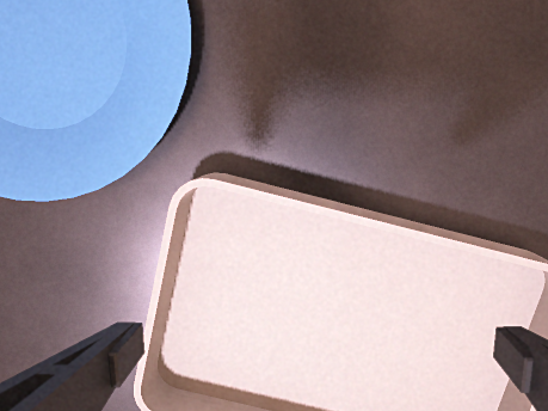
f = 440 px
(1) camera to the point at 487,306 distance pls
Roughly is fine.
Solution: ~23 cm.
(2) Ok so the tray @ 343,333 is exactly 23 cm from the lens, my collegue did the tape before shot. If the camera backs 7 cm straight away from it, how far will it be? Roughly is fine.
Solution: 30 cm.
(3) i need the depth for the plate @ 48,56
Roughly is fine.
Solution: ~22 cm.
